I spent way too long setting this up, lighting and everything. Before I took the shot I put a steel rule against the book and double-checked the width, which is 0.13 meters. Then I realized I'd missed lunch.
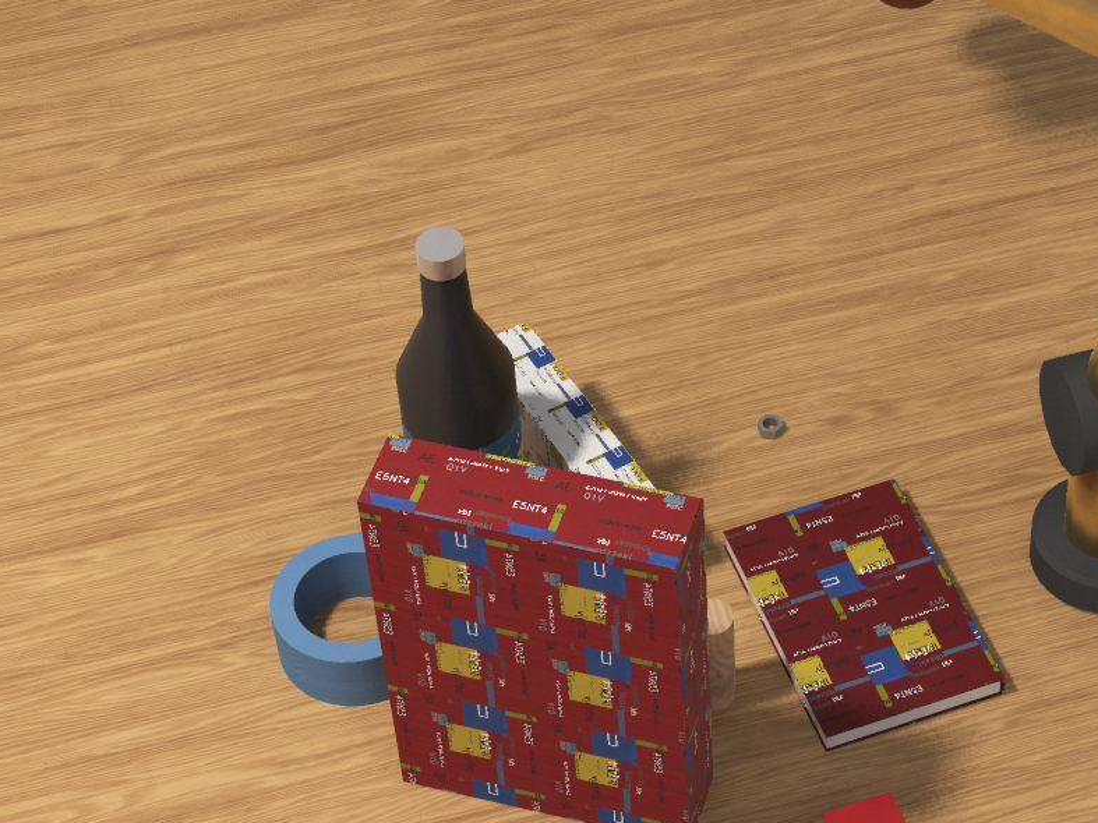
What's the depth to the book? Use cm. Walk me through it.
True span = 13.0 cm (given)
Edges: (777, 655), (945, 571)
Span in pixels = √((945 − 777)² + (655 − 571)²) = 188 px
Focal length ≈ 3170 px
Distance = focal length × true span / span in pixels = 3170 × 13.0 / 188 = 219.2 cm
